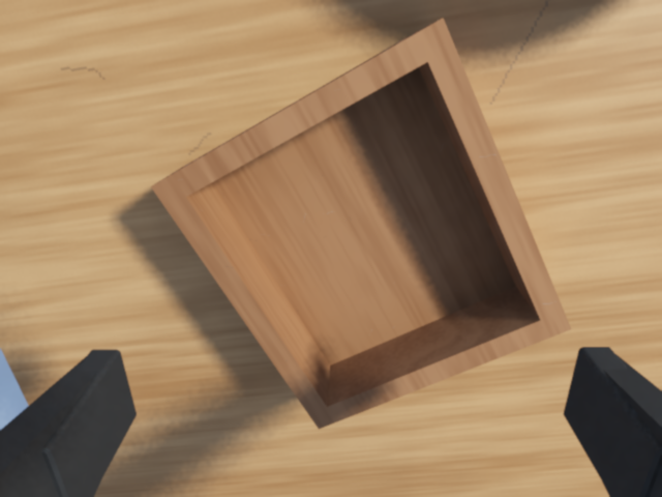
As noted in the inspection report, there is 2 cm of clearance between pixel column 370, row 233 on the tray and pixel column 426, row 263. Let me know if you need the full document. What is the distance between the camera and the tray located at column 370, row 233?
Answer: 14 cm
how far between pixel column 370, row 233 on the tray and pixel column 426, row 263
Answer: 2 cm
